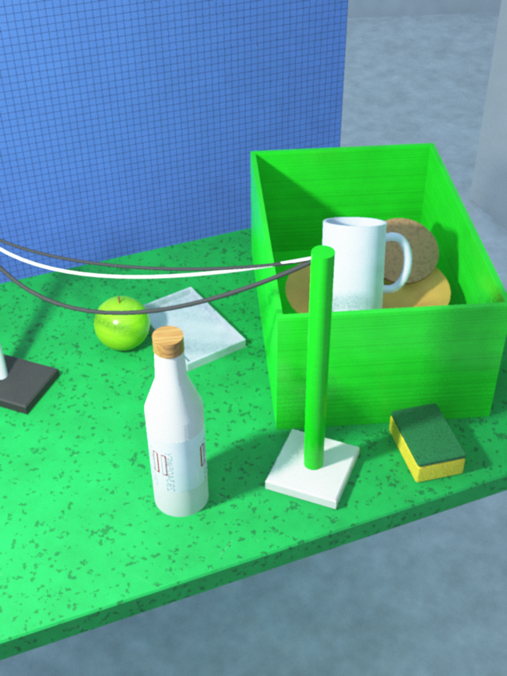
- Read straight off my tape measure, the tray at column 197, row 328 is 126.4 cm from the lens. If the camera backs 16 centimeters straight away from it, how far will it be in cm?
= 142.4
